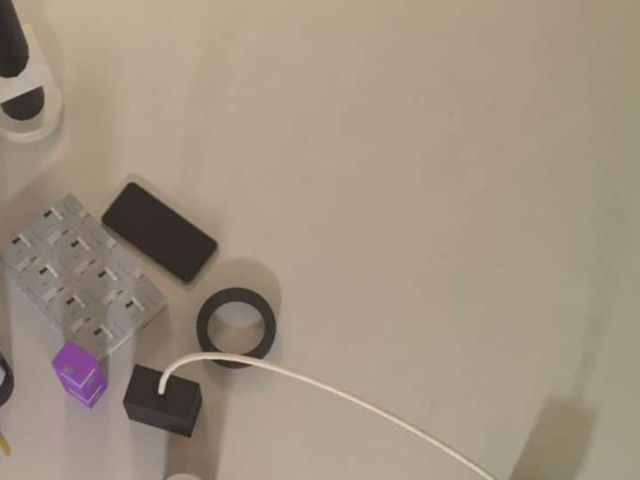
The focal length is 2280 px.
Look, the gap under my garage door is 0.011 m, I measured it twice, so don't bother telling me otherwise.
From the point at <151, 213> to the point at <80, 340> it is 0.2 m.
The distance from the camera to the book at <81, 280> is 2.96 m.
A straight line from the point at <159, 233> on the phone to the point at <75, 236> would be 0.11 m long.
